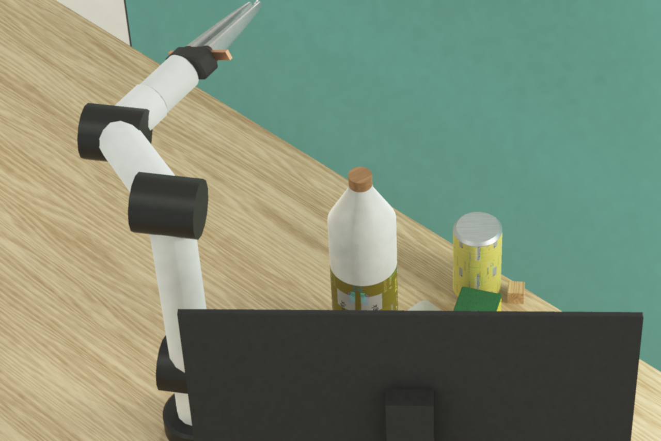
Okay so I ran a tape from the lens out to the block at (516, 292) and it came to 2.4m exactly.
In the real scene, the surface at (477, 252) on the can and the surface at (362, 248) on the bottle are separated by 0.2m, point to point.
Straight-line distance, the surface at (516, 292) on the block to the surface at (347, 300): 0.2m.
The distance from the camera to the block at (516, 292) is 2.4m.
